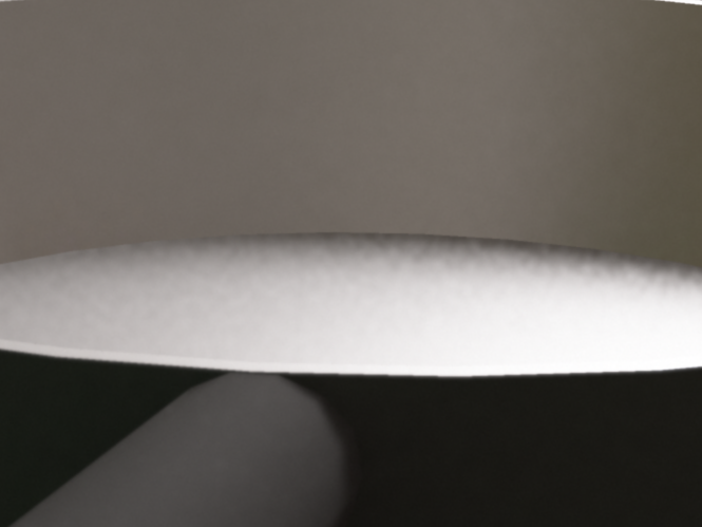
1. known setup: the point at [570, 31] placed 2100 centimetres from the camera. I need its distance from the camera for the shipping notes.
Roughly 49.7 centimetres. The 2100 centimetres figure must have the wrong number or unit.
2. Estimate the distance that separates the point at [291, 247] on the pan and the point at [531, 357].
7.4 centimetres.
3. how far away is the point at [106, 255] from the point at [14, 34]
4.4 centimetres.
